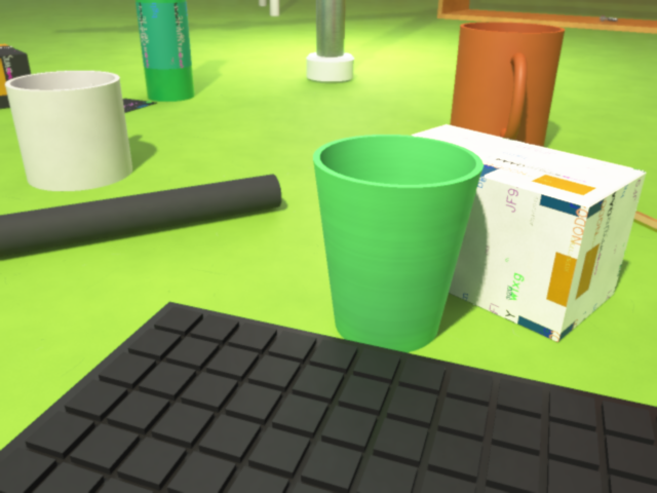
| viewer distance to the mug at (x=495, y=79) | 50.4 cm |
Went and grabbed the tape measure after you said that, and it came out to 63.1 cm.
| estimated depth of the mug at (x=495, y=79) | 63.1 cm |
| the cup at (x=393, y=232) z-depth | 29.9 cm |
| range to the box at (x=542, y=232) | 34.2 cm |
